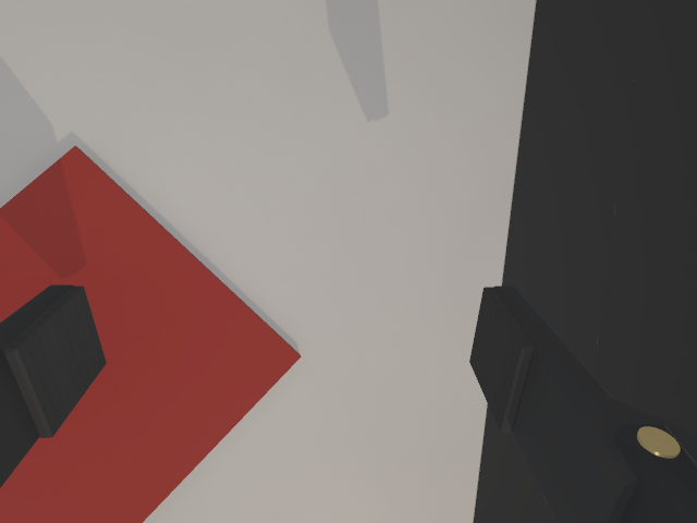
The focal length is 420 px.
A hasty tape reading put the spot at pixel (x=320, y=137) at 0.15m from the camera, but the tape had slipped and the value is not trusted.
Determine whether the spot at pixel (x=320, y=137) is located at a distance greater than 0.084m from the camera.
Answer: Yes.
